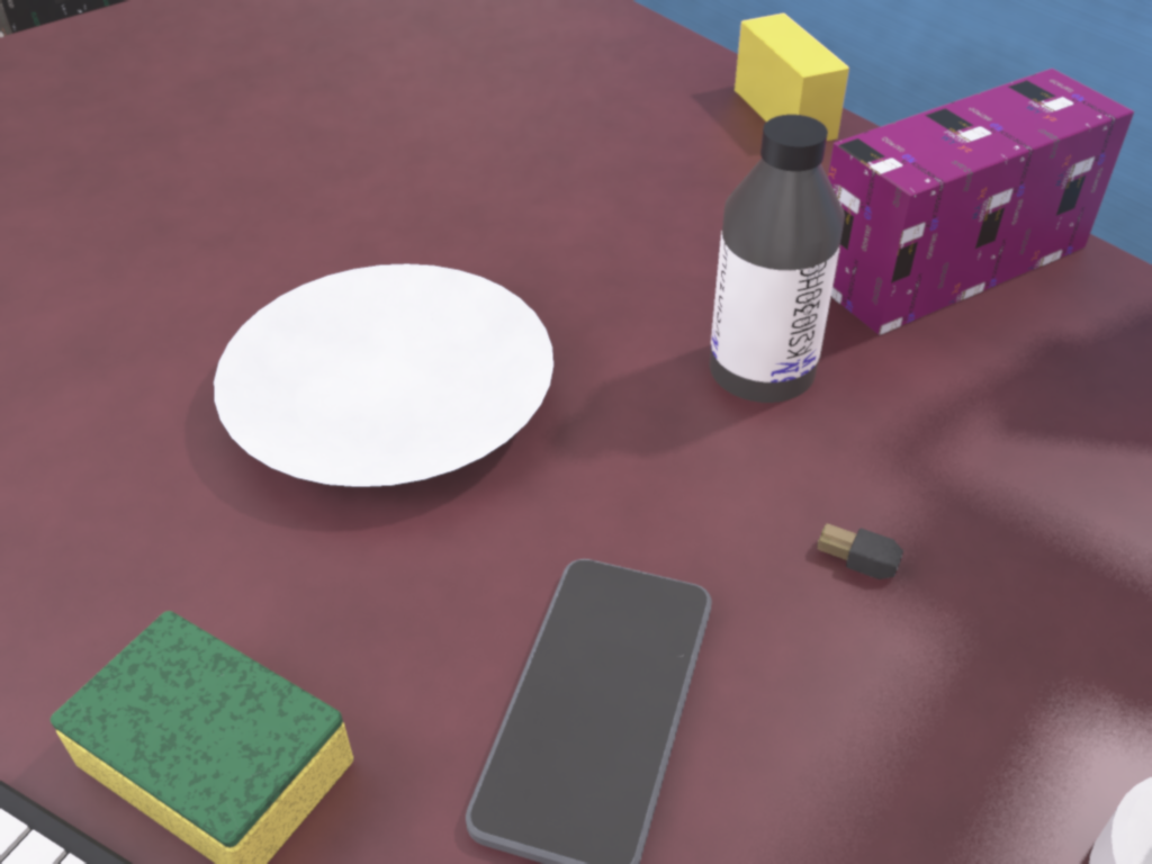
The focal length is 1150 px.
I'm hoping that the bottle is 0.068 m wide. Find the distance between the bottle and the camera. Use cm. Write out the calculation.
Real size: about 5.7 cm
Opposite edges: (721, 248), (835, 267)
Size in the image = sqrt((835 - 721)^2 + (267 - 248)^2) = 116 px
Distance = focal length * real size / size in the image = 1150 * 5.7 / 116 = 56.5 cm
